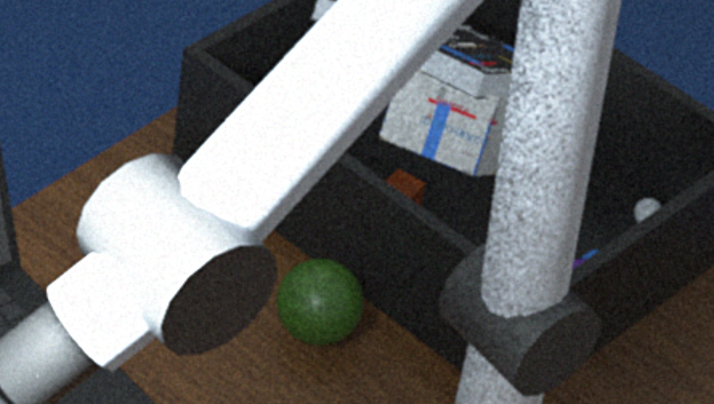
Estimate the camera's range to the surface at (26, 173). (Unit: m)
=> 3.22 m.
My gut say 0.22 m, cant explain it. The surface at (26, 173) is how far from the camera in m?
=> 3.22 m.
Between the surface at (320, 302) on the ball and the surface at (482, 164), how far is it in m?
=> 0.19 m.
